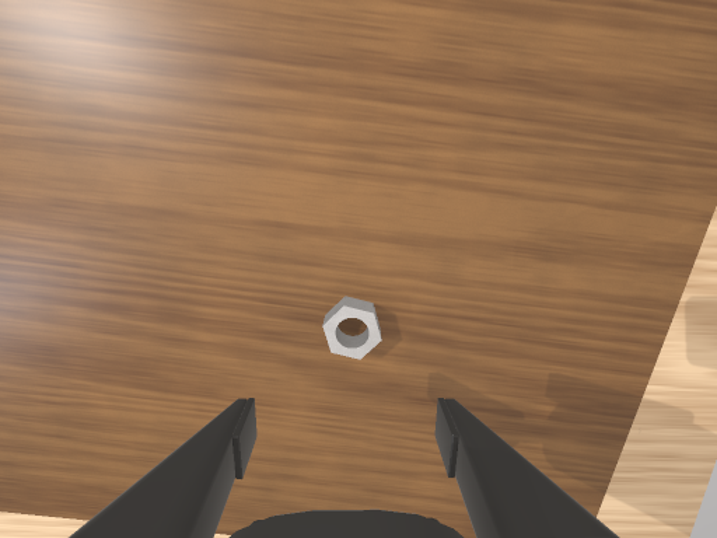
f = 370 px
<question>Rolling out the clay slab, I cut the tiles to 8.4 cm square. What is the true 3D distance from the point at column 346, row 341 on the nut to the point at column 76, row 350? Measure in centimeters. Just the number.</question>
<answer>18.3</answer>
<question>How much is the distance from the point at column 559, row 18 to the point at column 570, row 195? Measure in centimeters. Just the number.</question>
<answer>9.3</answer>
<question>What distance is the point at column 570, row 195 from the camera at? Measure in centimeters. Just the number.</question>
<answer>21.9</answer>
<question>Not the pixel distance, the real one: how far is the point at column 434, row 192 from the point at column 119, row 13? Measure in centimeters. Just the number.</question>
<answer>19.3</answer>
